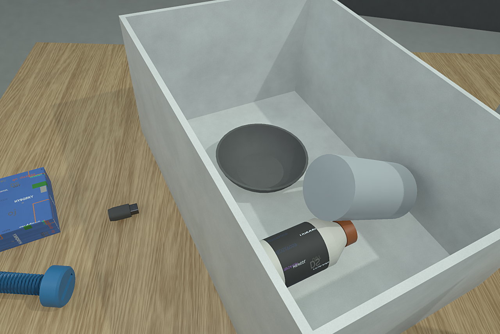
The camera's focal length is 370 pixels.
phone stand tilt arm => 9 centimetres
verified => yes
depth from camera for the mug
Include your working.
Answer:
Actual size ≈ 6.1 cm
Endpoints: (359, 158), (359, 219)
Size in the image = 219 − 158 = 61 px
Depth = focal length × actual size ÷ size in the image = 370 × 6.1 ÷ 61 = 37.0 cm
